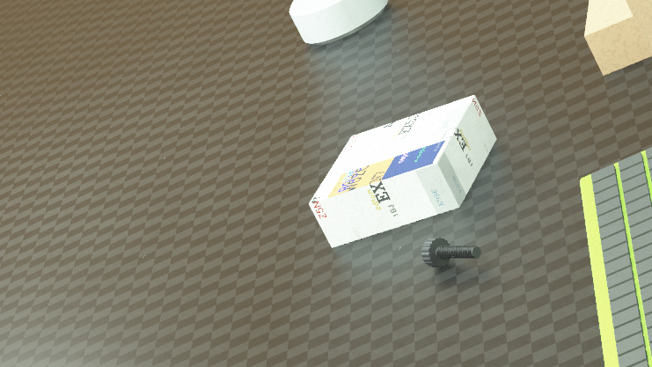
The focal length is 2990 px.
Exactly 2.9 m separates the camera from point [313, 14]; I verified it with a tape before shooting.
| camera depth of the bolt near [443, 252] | 2.2 m |
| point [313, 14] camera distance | 2.9 m |
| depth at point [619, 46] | 2.4 m |
